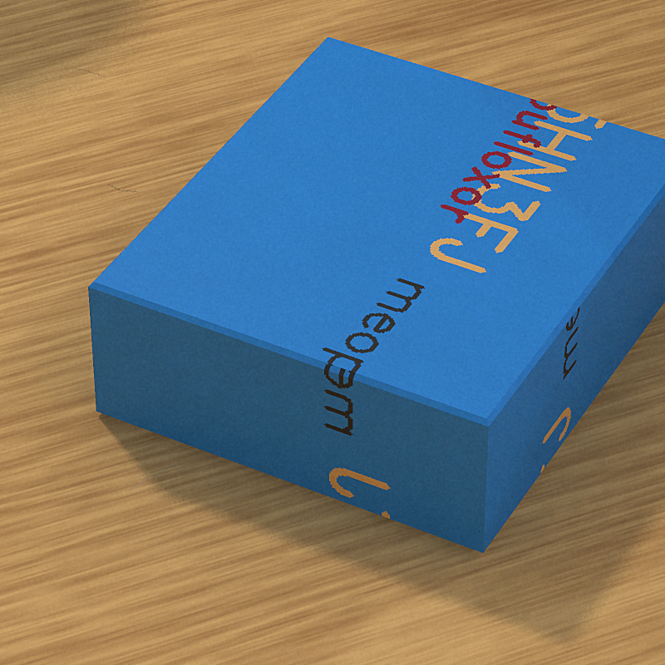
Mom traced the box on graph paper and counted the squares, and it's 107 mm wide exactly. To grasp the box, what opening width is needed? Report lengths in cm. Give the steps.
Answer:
Physical span ≈ 10.7 cm (your figure)
No estimate is needed, so the answer is 10.7 cm.
